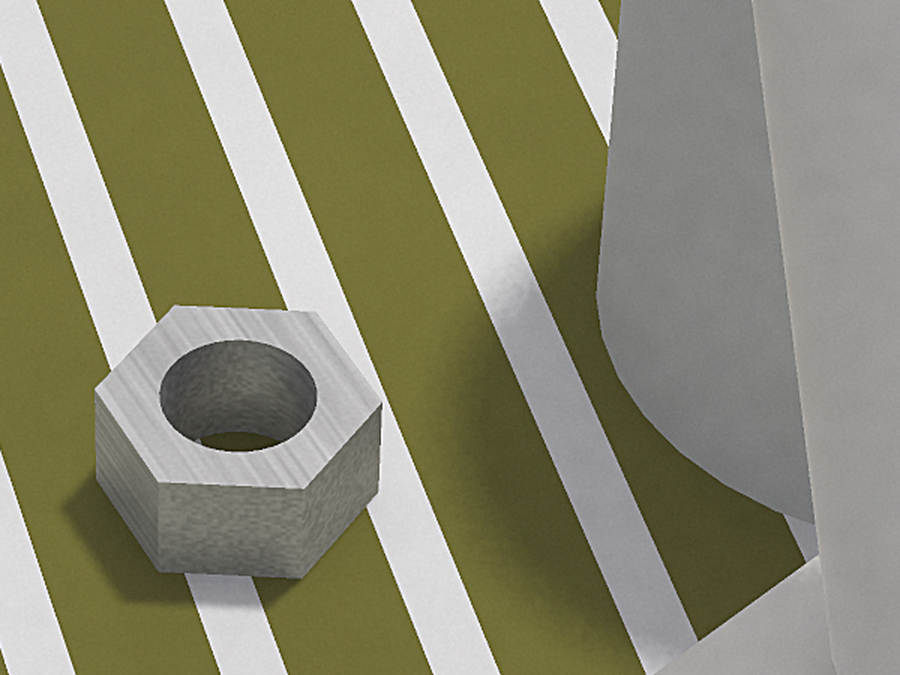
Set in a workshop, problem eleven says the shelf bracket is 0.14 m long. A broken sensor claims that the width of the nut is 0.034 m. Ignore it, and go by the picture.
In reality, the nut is 0.037 m wide.
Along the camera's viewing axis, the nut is 0.672 m out.
